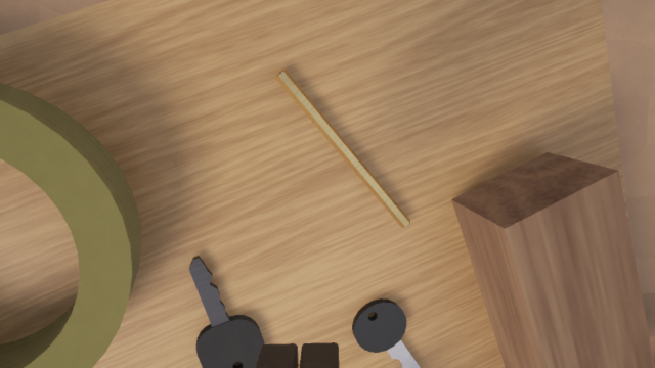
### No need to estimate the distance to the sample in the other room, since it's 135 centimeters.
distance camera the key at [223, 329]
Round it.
Its depth is about 17 centimeters.

